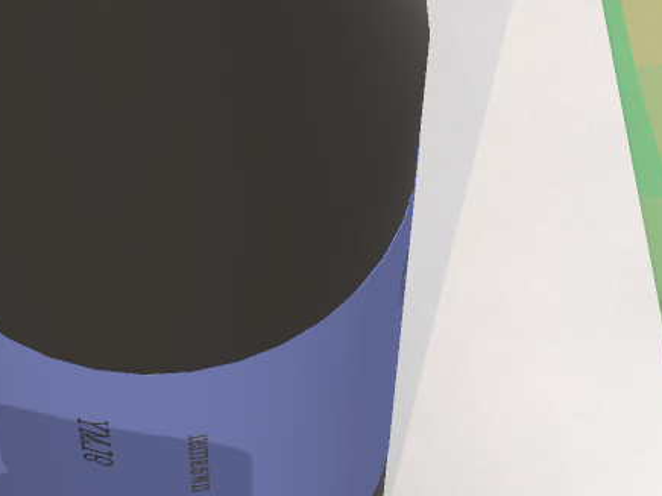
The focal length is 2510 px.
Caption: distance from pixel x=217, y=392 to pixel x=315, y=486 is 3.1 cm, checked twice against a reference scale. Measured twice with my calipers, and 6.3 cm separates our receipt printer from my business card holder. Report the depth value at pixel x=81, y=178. That's 18.2 cm.
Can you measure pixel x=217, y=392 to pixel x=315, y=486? It comes to 3.1 cm.
